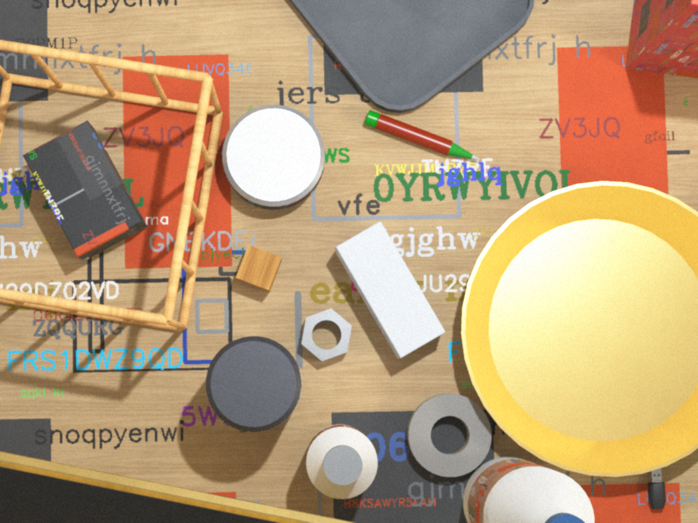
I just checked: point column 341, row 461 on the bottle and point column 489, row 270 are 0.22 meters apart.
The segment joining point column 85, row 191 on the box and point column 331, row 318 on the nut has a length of 0.23 meters.
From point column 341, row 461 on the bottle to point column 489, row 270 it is 0.22 meters.
